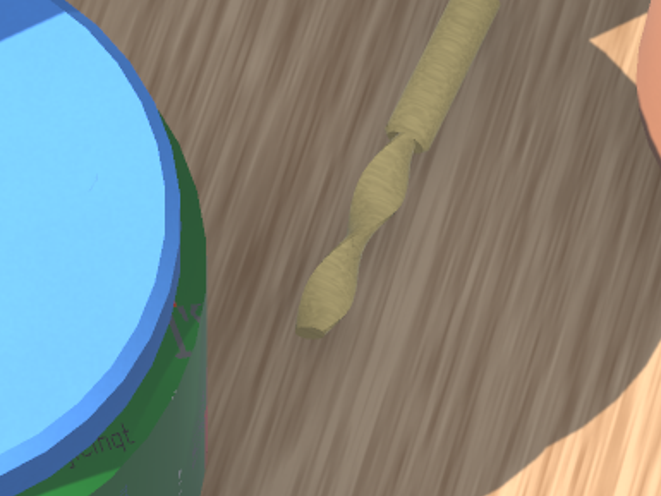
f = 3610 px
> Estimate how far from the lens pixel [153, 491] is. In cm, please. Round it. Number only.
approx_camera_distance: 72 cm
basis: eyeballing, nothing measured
52
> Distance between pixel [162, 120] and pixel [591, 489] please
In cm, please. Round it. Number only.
11
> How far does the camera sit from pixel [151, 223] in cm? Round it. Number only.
49
